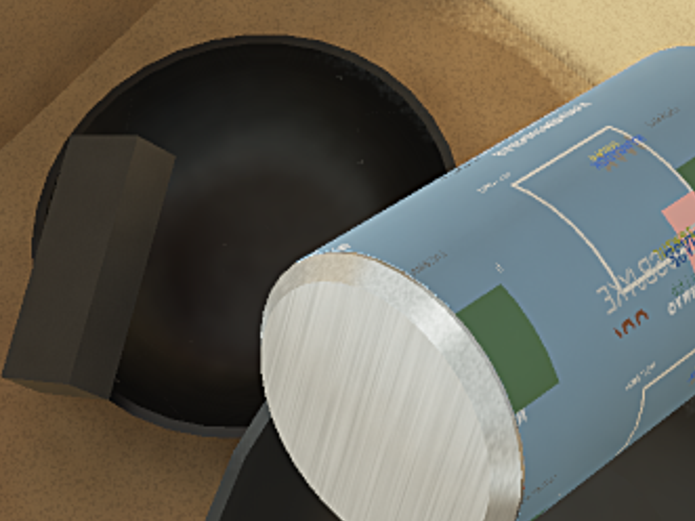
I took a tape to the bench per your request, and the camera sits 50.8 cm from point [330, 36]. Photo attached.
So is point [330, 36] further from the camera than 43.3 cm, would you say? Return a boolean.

True

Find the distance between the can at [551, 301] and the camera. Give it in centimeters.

31

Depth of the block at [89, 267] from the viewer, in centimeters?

44.9

